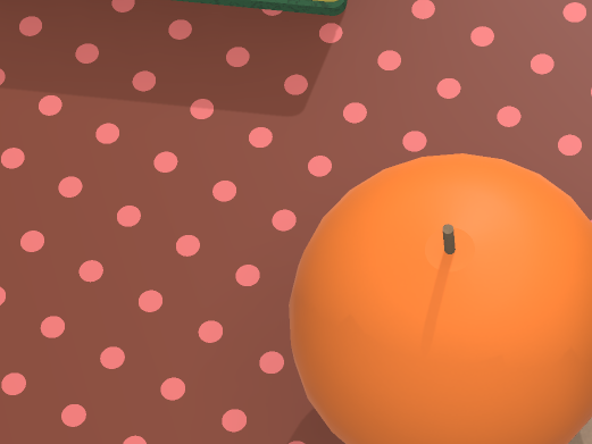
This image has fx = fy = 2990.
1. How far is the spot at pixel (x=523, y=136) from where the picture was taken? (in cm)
Seen from the camera, the spot at pixel (x=523, y=136) lies at a depth of 77.7 cm.
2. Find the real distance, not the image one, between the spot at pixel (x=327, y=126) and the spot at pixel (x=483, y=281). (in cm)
Taking depth into account, the spot at pixel (x=327, y=126) and the spot at pixel (x=483, y=281) are 11.9 cm apart.
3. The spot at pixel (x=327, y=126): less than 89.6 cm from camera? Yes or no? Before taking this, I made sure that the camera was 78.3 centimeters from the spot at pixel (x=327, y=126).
Yes
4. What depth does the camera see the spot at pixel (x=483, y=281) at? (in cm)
Measured from the camera, the spot at pixel (x=483, y=281) is 67.6 cm away.
